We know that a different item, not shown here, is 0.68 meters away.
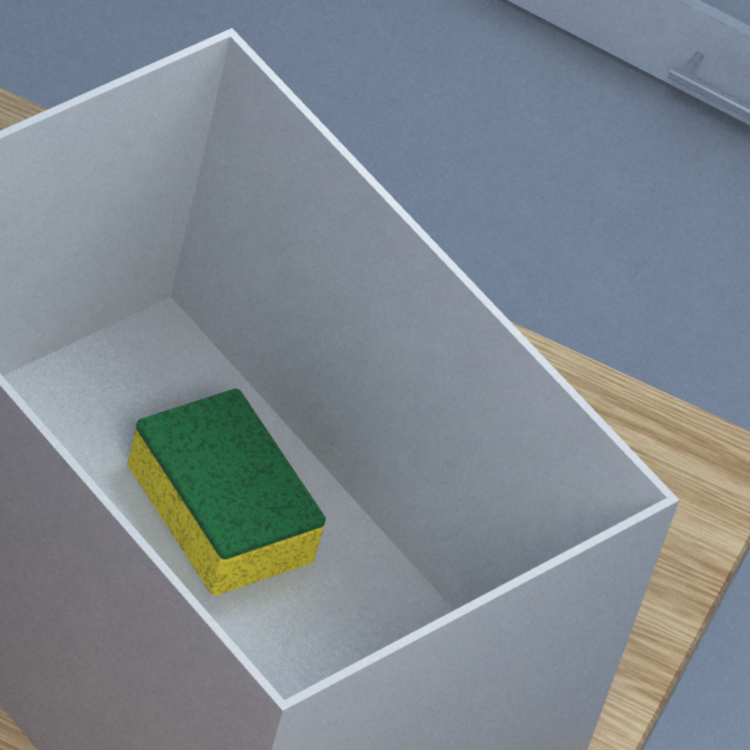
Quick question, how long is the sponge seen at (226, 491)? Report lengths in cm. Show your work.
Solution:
Depth: about 269.4 cm
Endpoints: (172, 408), (279, 573)
Size in pixels = sqrt((279 - 172)^2 + (573 - 408)^2) = 197 px
Focal length: about 4860 px
Real size = depth * size in pixels / focal length = 269.4 * 197 / 4860 = 10.9 cm
